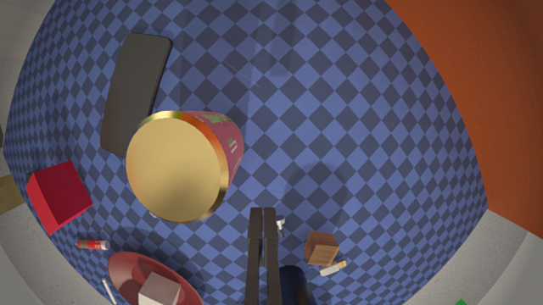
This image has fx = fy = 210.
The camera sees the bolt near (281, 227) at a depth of 23.1 centimeters.
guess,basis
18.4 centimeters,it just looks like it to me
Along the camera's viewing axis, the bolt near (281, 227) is 23.1 centimeters out.
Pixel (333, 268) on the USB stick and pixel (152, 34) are 38.9 centimeters apart.
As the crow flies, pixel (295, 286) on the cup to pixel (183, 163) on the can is 19.8 centimeters.
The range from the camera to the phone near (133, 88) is 19.5 centimeters.
